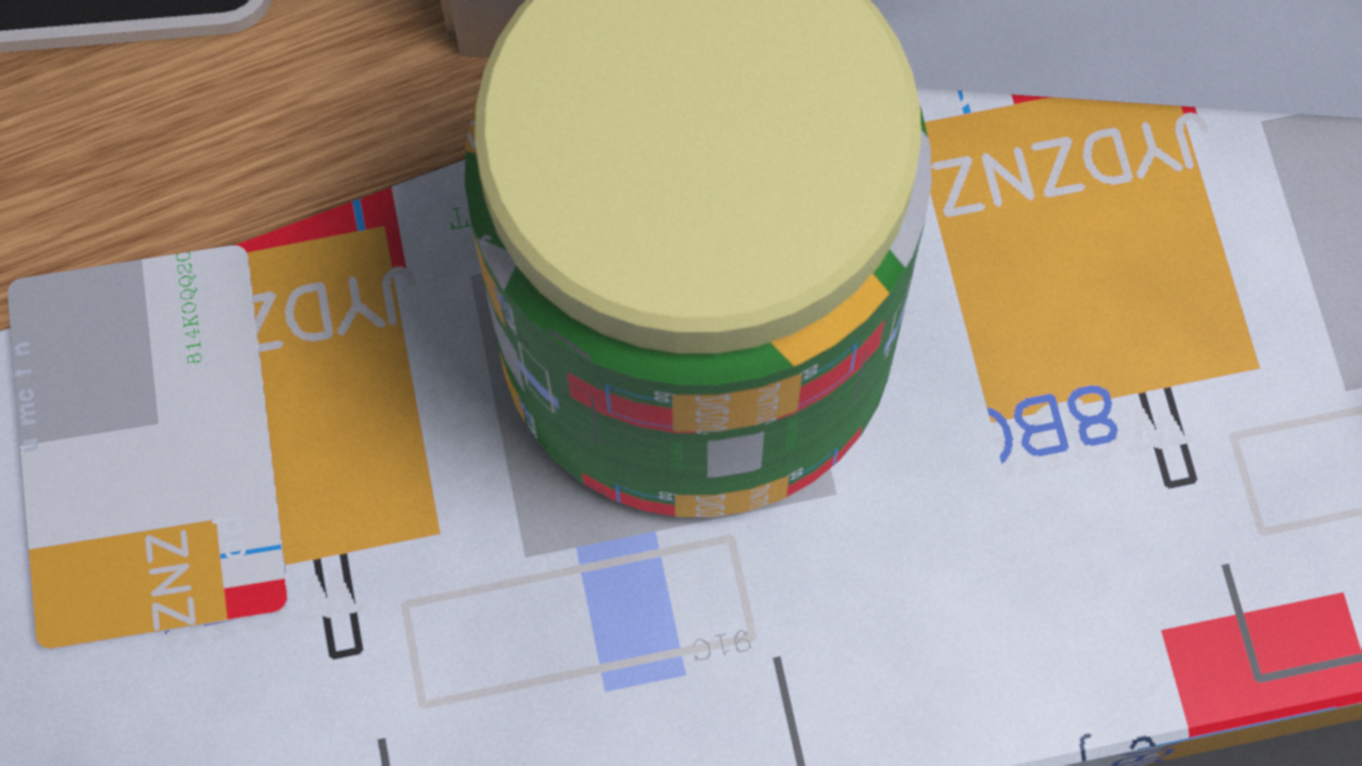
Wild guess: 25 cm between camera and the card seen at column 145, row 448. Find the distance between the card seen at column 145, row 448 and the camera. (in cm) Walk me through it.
Actual size ≈ 5.4 cm
Edge pixels: (21, 461), (267, 432)
Size in pixels = √((267 - 21)² + (461 - 432)²) = 248 px
Focal length ≈ 2440 px
Distance from the camera = focal length · actual size / size in pixels = 2440 · 5.4 / 248 = 53.1 cm
